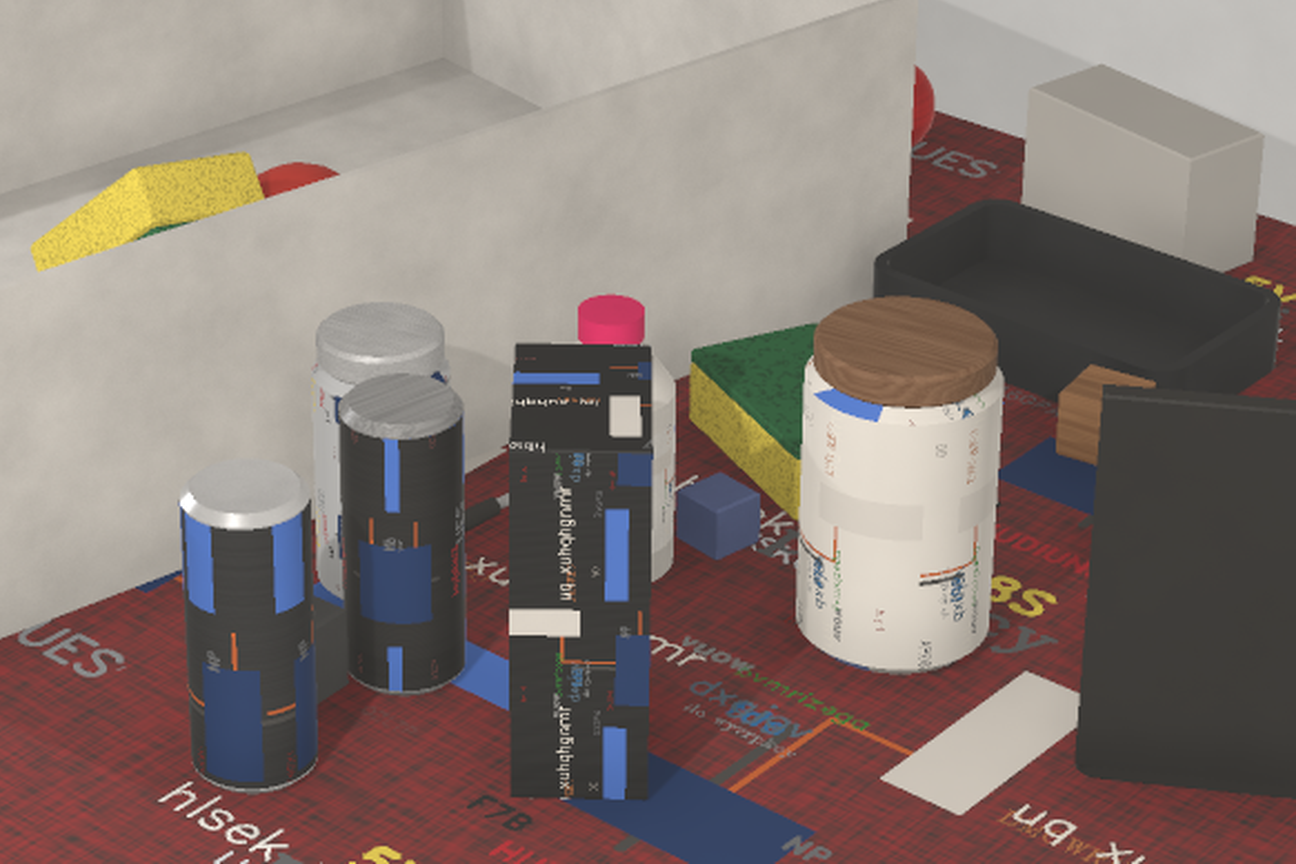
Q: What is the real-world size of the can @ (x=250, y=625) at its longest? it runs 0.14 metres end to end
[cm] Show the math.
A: Actual span: about 14.0 cm, as given
Answer: 14.0 cm
